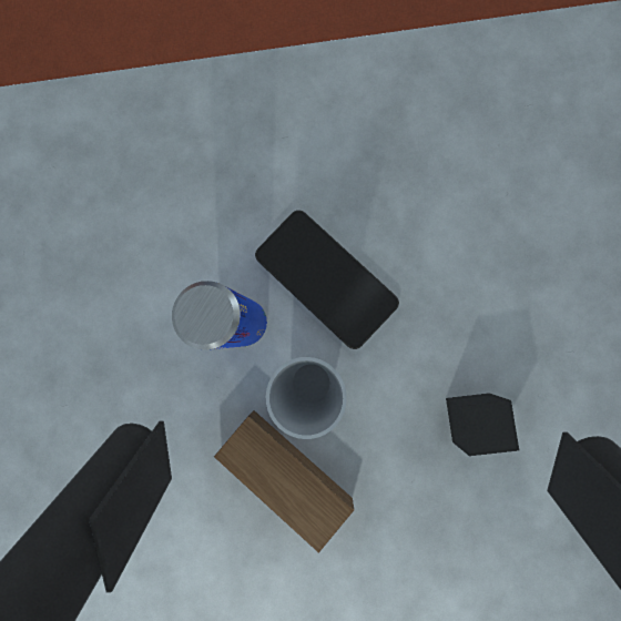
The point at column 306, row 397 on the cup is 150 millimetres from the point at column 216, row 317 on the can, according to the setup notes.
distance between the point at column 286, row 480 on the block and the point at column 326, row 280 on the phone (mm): 193
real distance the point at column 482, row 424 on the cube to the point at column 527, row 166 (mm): 263
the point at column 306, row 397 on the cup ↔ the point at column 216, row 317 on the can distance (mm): 150
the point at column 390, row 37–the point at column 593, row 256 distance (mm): 311
